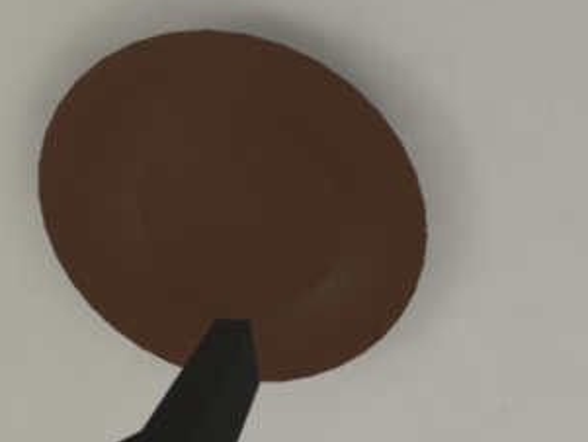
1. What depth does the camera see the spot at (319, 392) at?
30.3 centimeters
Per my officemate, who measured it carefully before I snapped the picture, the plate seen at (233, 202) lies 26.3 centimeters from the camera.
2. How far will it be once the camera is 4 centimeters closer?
22.3 centimeters
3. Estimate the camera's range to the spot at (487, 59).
21.9 centimeters
